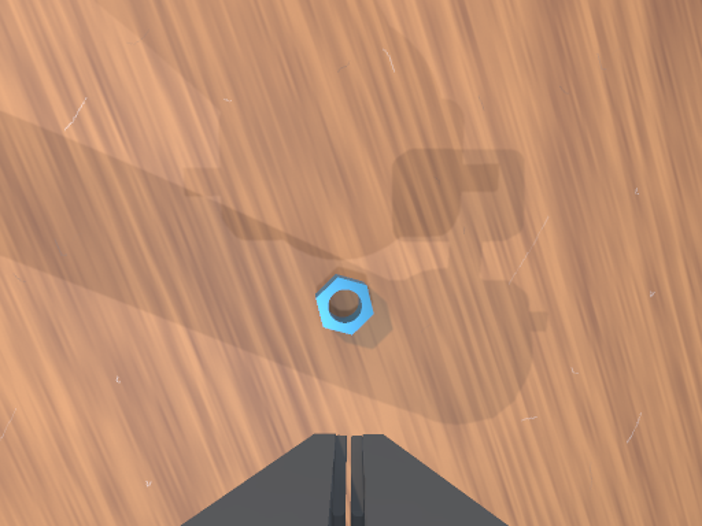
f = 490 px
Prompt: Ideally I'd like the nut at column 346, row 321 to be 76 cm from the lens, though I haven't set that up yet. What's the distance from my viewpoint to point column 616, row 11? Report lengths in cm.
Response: 25.4 cm

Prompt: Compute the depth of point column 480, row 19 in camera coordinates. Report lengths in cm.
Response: 24.8 cm

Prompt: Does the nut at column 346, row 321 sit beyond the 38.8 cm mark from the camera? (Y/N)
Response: N

